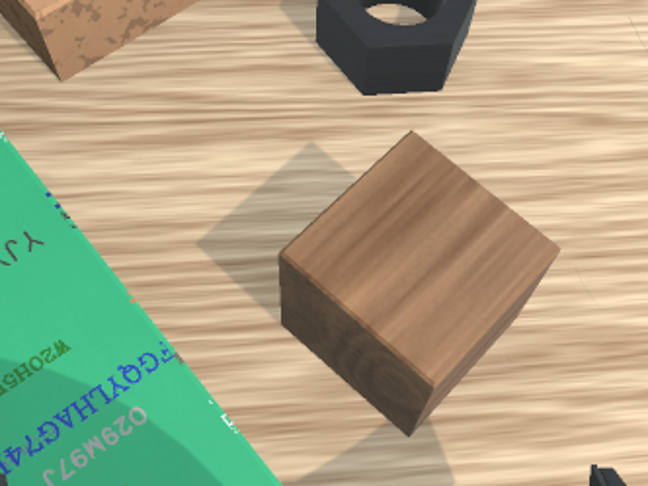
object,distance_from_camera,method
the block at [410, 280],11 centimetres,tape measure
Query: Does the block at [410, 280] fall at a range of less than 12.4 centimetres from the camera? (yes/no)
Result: yes
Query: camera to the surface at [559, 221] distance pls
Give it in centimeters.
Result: approximately 14.5 centimetres
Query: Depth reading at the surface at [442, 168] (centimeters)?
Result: approximately 11.8 centimetres
